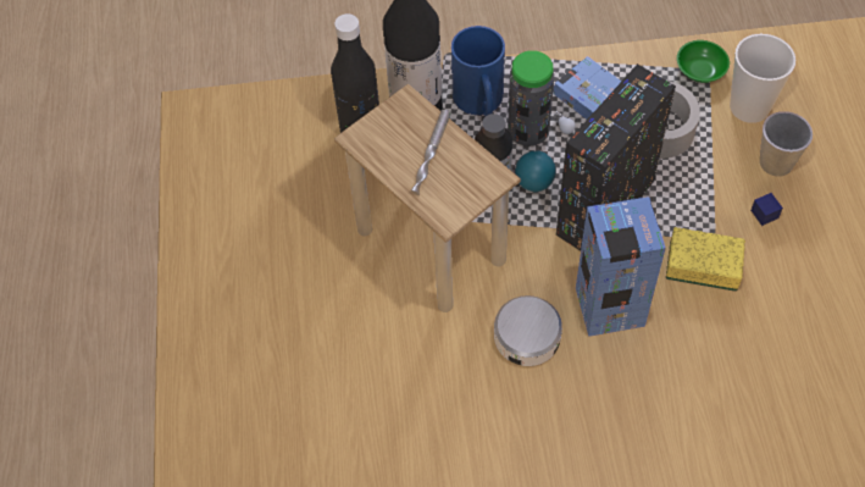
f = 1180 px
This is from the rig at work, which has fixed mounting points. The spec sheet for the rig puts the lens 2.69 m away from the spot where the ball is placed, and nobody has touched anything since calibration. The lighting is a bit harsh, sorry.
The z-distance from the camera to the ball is 2.69 m.
